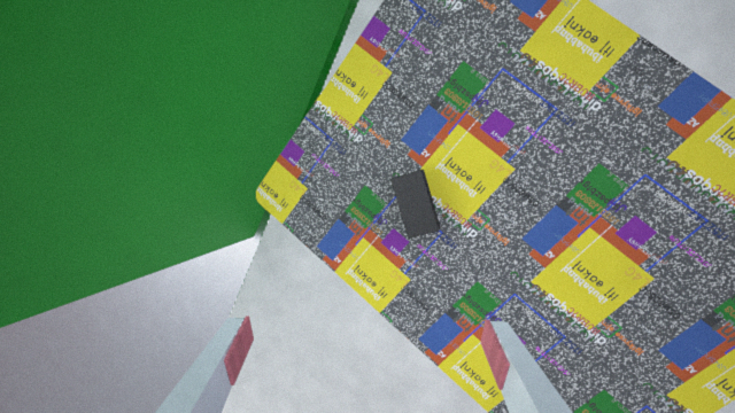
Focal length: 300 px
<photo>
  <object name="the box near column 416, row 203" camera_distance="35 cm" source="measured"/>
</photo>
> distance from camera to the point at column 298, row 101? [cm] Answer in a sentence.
The camera is separated from the point at column 298, row 101 by 98 cm.
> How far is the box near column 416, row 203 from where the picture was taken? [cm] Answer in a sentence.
The scene depth at the box near column 416, row 203 is 35 cm.
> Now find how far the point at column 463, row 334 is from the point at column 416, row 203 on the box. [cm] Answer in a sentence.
Taking depth into account, the point at column 416, row 203 on the box and the point at column 463, row 334 are 19 cm apart.
